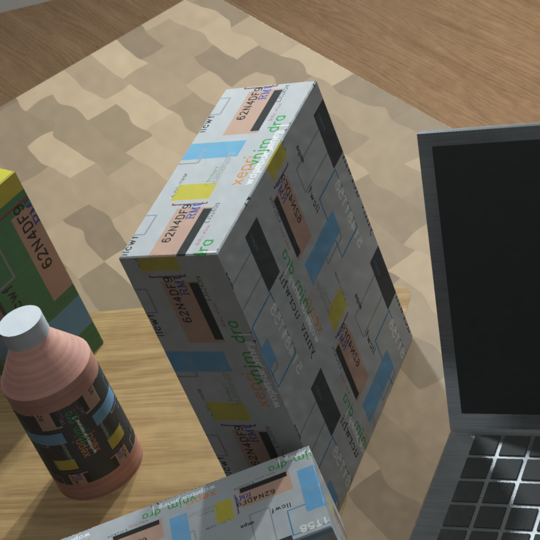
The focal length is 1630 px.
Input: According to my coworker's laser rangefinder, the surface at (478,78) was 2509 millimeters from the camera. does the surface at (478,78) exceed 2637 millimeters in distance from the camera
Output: nope
